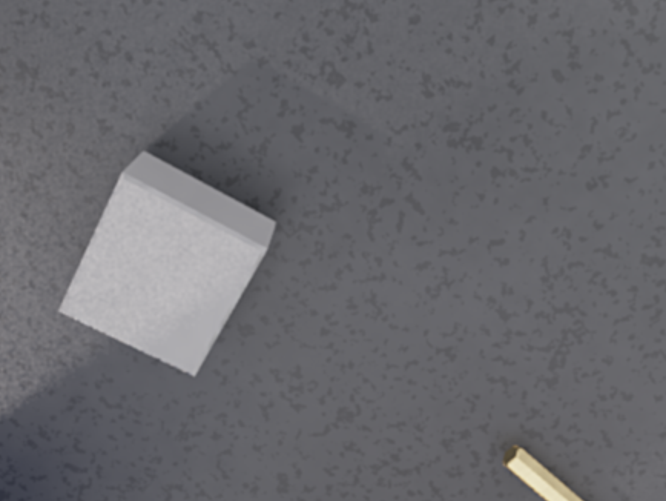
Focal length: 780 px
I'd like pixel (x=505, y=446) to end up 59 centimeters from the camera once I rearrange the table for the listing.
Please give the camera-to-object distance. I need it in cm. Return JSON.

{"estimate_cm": 19.9}

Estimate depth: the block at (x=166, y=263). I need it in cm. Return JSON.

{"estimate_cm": 16.4}

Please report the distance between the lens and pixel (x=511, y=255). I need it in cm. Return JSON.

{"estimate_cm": 17.8}

